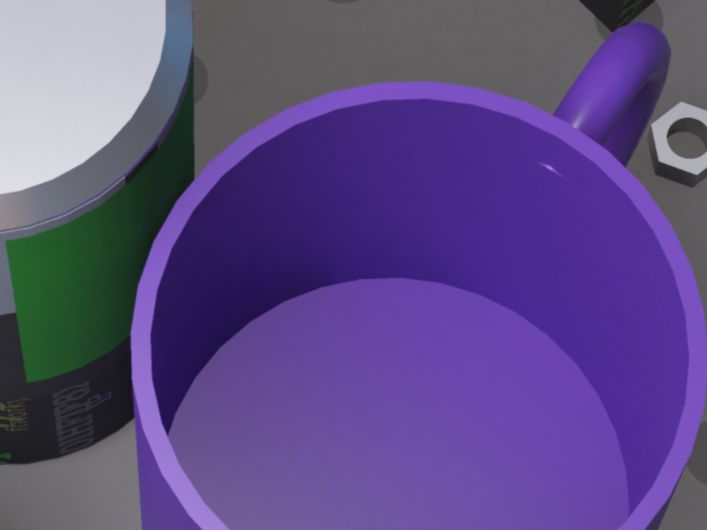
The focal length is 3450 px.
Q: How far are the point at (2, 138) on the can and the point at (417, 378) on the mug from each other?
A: 0.136 metres
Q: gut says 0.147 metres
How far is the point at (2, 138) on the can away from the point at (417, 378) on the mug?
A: 0.136 metres
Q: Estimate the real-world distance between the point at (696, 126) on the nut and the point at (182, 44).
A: 0.153 metres
